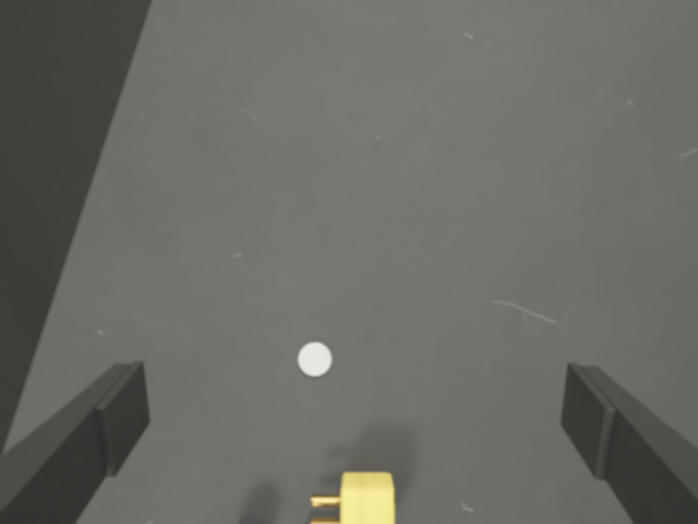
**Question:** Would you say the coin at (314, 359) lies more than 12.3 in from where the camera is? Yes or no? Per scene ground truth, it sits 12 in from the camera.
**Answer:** No.

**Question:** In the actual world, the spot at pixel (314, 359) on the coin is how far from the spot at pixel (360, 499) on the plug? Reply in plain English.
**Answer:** Straight line: 3 in.

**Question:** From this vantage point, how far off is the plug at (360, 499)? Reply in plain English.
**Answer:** 10.7 in.

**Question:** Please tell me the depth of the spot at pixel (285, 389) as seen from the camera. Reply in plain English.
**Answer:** The depth is 12 in.

